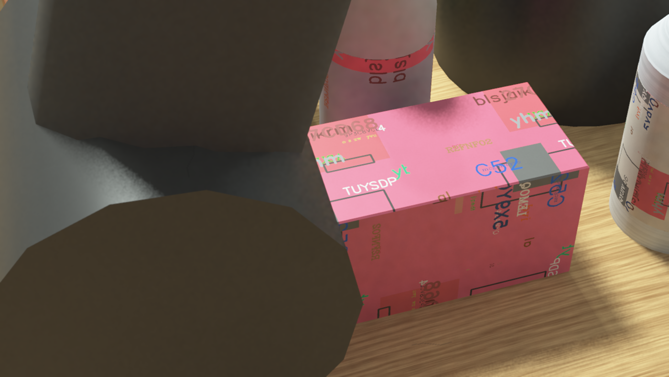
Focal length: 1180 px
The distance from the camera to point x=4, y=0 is 20.6 in.
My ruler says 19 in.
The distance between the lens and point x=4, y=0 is 19 in.
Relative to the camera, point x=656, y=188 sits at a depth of 21.1 in.
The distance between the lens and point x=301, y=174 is 11.9 in.
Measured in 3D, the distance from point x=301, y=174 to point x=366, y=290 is 8.5 in.
